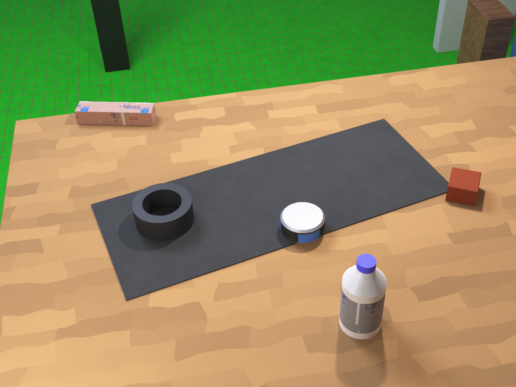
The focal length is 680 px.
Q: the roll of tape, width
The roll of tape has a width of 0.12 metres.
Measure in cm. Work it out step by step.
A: Real span ≈ 12.0 cm (as stated)
No estimate is needed, so the answer is 12.0 cm.
